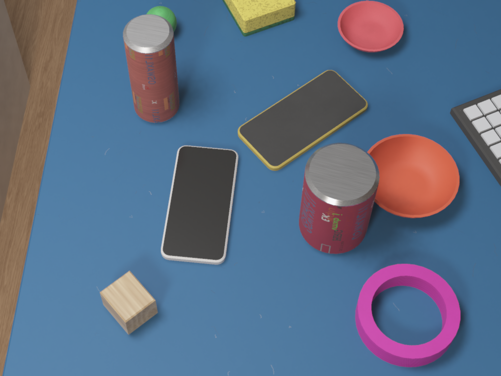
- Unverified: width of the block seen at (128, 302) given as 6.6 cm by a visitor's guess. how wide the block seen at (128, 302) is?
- about 4.2 cm
